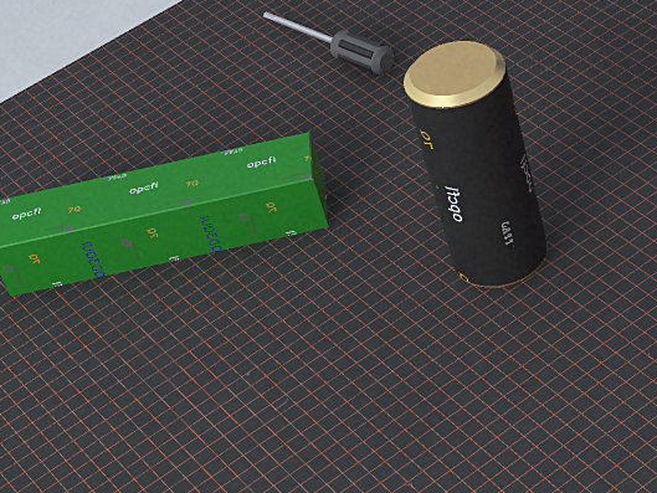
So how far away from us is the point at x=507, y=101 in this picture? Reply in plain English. 1041 mm from the camera.
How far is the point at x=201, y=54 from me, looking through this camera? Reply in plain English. Maybe 1343 mm.
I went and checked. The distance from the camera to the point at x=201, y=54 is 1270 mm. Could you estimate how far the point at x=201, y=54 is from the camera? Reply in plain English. I'll go with the given 1270 mm.
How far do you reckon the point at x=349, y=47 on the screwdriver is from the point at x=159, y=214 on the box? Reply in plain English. Straight line: 176 mm.
